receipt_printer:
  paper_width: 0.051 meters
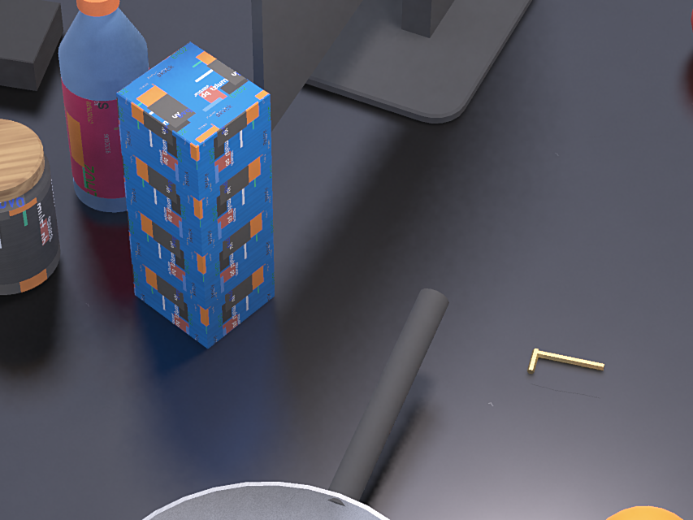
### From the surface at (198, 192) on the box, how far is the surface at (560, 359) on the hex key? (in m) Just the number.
0.3

